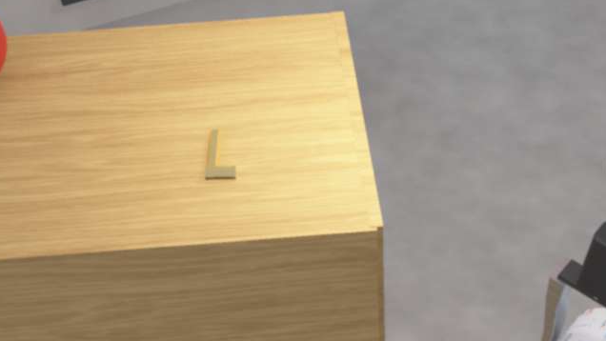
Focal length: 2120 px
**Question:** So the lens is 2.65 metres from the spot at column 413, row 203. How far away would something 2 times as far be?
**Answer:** That would be 5.3 metres.

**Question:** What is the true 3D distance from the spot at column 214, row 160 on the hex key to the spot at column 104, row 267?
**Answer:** It comes to 0.12 metres.

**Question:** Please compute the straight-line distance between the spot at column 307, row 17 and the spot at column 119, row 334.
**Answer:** 0.35 metres

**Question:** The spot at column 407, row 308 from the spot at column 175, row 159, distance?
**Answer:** It comes to 0.93 metres.

